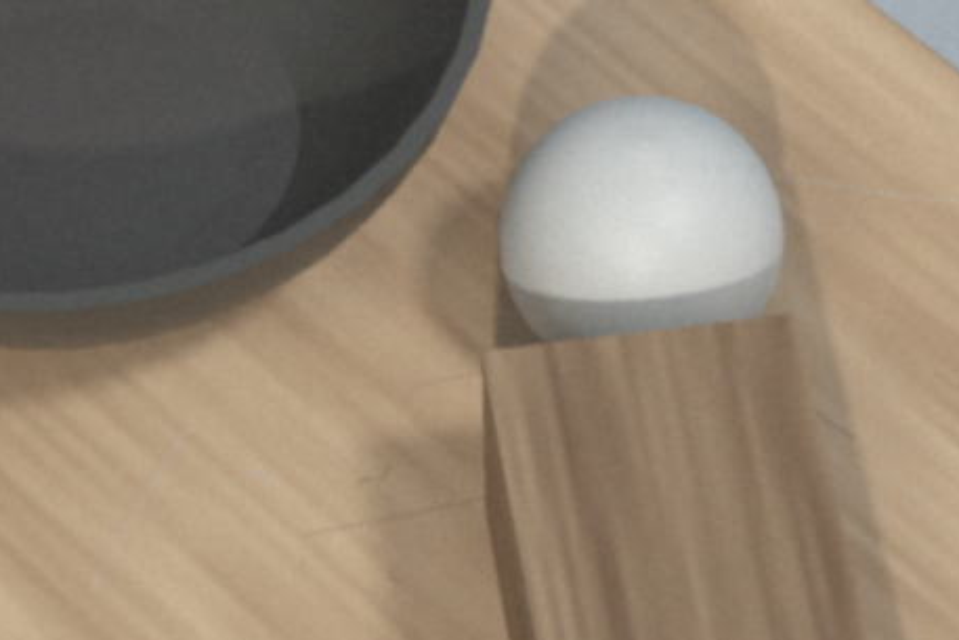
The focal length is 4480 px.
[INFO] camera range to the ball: 24 inches
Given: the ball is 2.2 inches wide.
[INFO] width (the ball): 2.2 inches
